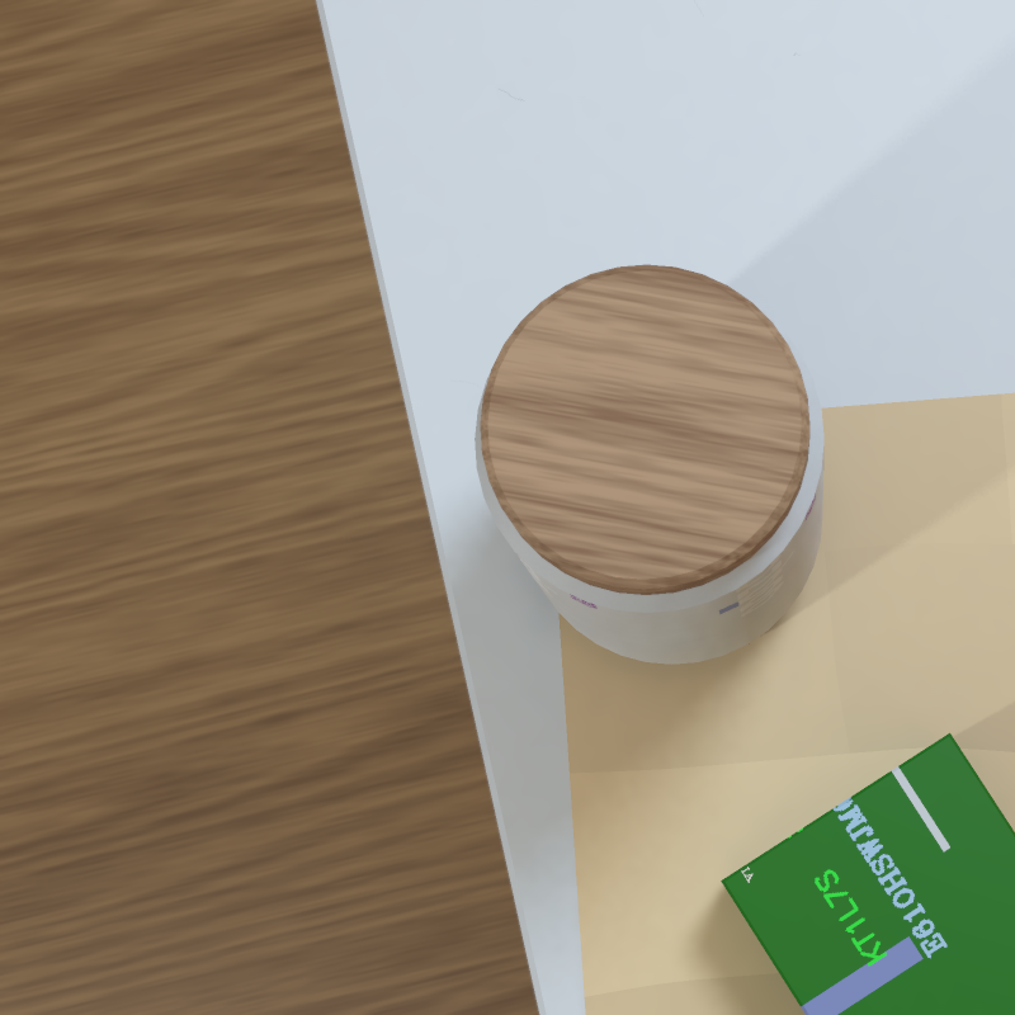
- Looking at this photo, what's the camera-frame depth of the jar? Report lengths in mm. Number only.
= 670
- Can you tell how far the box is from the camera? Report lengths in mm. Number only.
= 768
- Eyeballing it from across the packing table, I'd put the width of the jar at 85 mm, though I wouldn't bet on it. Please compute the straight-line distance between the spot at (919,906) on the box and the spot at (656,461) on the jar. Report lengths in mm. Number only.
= 166
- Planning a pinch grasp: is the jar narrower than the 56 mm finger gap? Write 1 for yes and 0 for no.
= 0
